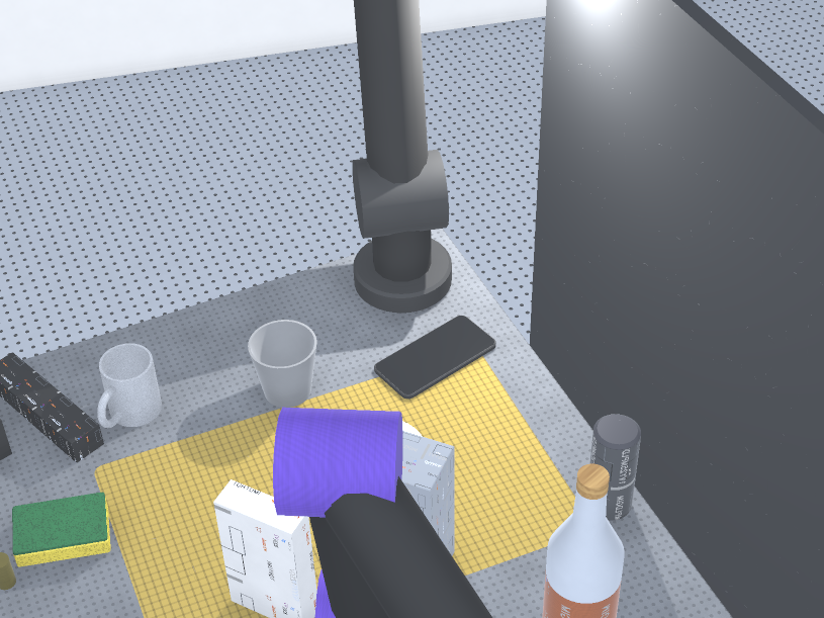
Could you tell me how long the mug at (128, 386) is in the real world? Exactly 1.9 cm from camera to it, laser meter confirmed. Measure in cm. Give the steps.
1.9 cm can't be right, so I'll go by the picture.
Distance from the camera ≈ 185.9 cm
Opposite edges: (129, 343), (129, 426)
Size in the image = 426 − 343 = 83 px
Focal length ≈ 1460 px
Actual size = distance from the camera × size in the image ÷ focal length = 185.9 × 83 ÷ 1460 = 10.6 cm
